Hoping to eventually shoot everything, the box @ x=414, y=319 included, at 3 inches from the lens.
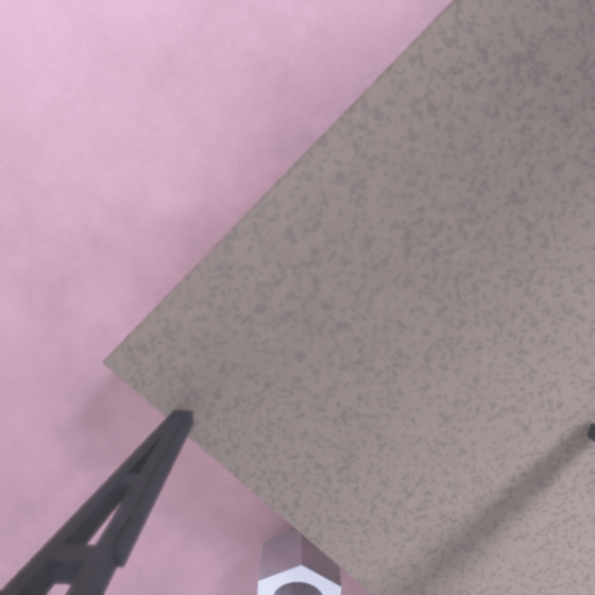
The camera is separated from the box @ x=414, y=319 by 3.6 inches.
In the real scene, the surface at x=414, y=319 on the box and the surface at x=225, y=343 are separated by 2 inches, point to point.
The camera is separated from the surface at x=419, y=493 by 4.1 inches.
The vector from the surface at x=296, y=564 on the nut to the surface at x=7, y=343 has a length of 5.4 inches.
